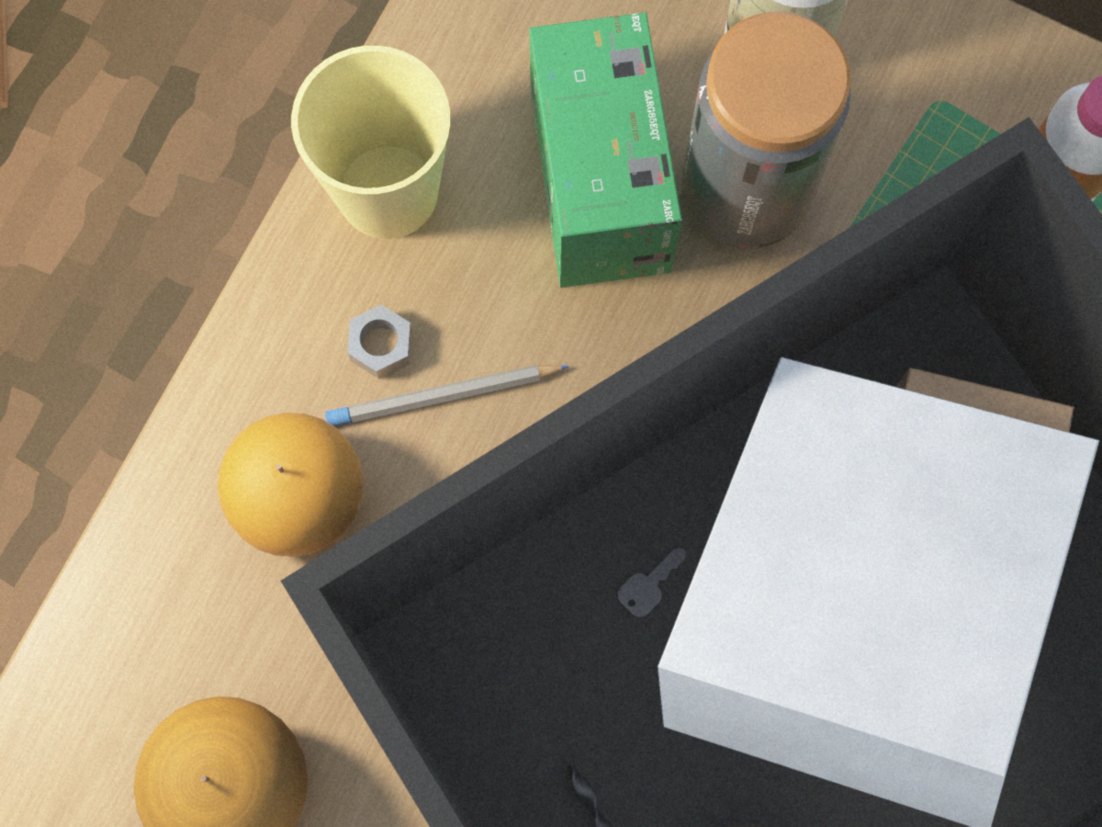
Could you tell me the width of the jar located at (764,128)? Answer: 70 mm
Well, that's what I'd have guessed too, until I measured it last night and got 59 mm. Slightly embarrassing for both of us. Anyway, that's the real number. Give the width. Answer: 59 mm
